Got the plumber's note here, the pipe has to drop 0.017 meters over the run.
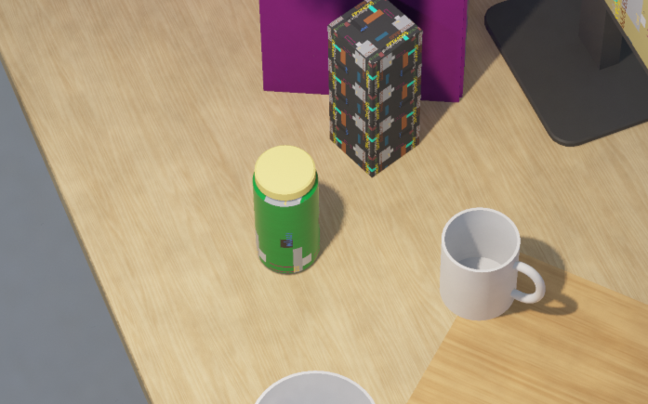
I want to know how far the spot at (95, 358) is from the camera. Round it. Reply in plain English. The camera depth at the spot at (95, 358) is 3.8 meters.
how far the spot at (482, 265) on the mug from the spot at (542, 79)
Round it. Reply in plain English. The segment joining the spot at (482, 265) on the mug and the spot at (542, 79) has a length of 0.3 meters.
